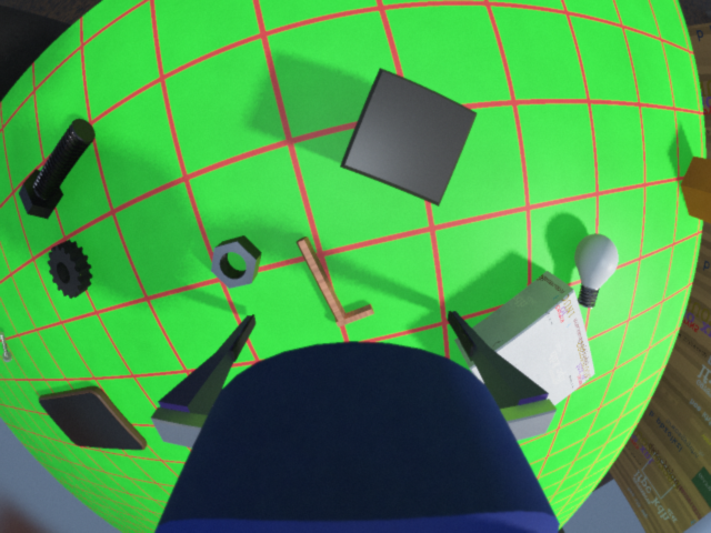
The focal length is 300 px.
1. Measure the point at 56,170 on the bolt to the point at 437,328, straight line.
210 mm
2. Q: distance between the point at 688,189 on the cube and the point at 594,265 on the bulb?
129 mm
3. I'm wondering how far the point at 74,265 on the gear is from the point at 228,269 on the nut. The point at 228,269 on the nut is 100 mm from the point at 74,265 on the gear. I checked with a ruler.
100 mm
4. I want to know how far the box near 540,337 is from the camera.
128 mm
